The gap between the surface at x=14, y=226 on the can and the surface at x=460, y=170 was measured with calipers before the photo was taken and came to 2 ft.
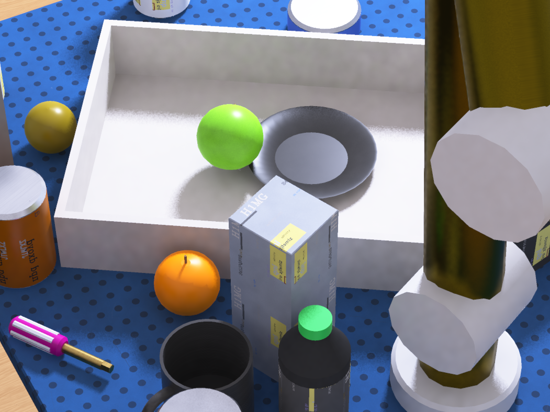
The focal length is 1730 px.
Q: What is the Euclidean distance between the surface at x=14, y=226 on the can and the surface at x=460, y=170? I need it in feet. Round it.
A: I'll go with the given 2 ft.
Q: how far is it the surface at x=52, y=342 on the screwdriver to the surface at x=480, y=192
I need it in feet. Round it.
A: It comes to 2 ft.
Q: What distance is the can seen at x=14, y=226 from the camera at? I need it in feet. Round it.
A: That's 6 ft.
